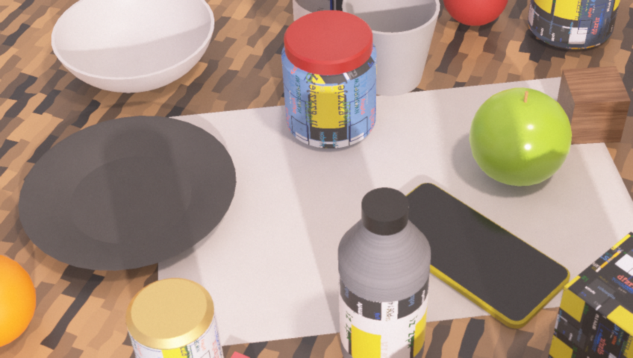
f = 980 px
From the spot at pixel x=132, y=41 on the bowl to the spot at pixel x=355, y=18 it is 26 centimetres.
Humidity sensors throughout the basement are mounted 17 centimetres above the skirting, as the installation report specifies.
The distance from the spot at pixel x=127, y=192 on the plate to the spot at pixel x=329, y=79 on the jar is 20 centimetres.
